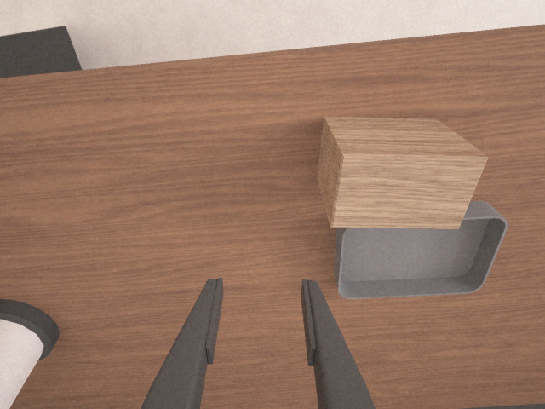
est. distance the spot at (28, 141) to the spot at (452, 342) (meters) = 0.5
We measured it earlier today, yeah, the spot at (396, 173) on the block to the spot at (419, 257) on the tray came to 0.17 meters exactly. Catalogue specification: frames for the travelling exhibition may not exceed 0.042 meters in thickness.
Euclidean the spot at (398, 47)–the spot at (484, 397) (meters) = 0.53
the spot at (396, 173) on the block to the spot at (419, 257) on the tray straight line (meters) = 0.17
